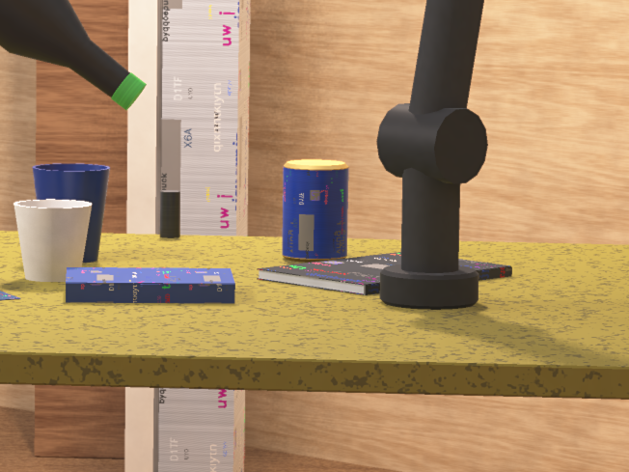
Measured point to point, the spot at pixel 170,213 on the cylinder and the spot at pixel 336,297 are 0.52 meters apart.
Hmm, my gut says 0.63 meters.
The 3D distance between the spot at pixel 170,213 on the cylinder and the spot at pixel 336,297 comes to 0.52 meters.
